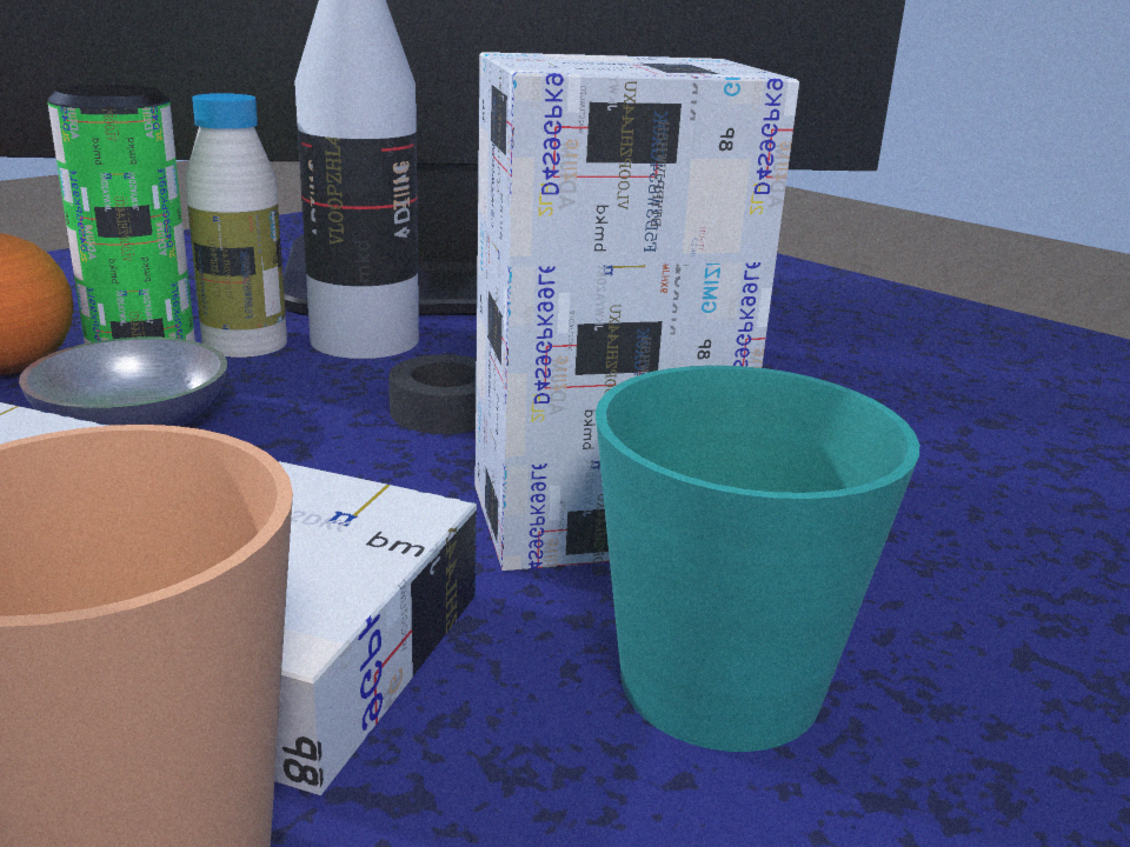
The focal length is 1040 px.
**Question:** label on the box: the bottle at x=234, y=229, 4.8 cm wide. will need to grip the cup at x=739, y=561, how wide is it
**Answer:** About 8.1 cm

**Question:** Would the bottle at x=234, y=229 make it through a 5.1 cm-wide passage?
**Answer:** Yep

